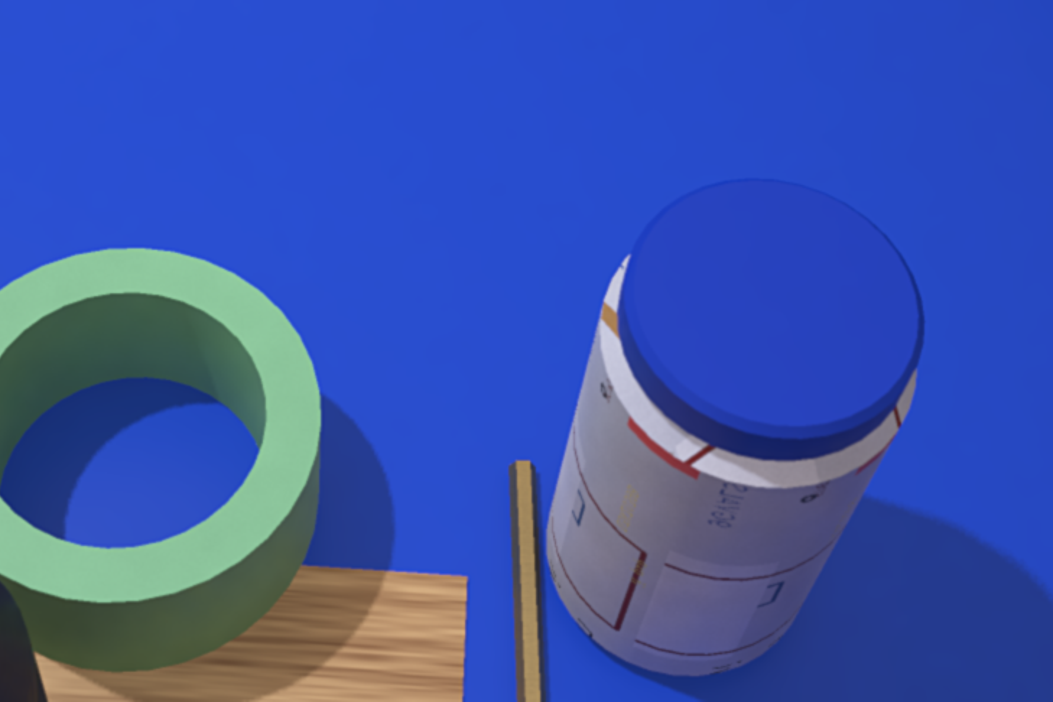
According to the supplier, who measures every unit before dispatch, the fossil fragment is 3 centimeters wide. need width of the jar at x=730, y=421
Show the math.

Depth ≈ 45.4 cm
Edge pixels: (591, 352), (858, 499)
Size in the image = √((858 - 591)² + (499 - 352)²) = 305 px
Focal length ≈ 1960 px
Actual size = depth · size in the image / focal length = 45.4 · 305 / 1960 = 7.1 cm
